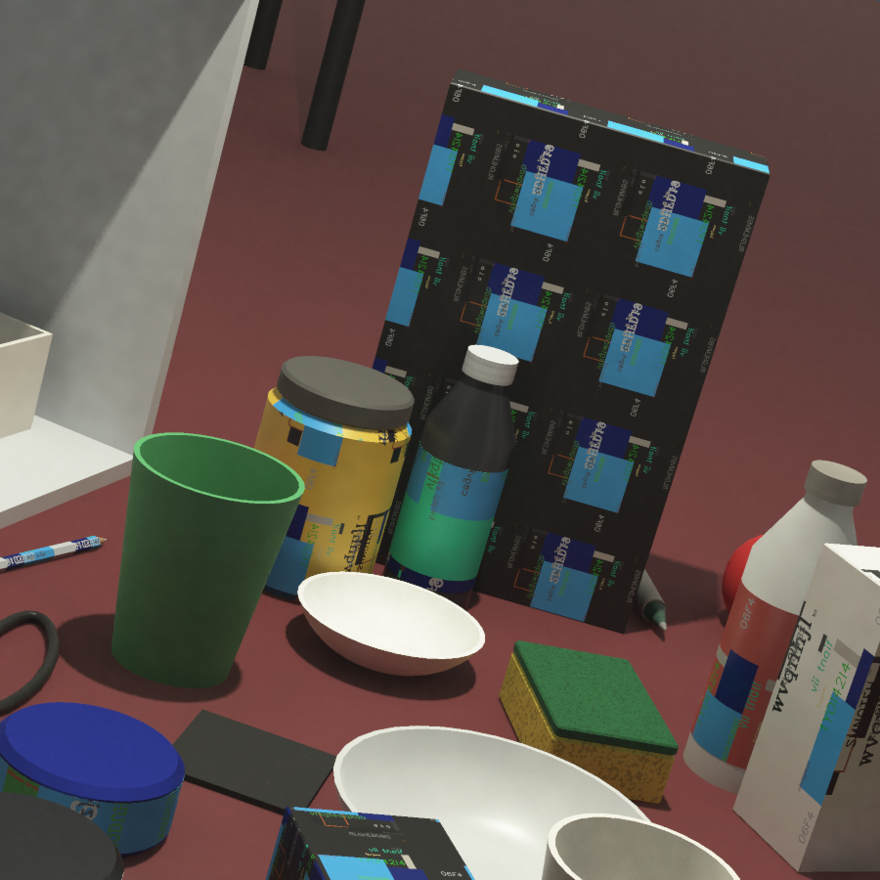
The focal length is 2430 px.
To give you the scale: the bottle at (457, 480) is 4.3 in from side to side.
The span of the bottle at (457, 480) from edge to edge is 4.3 in.
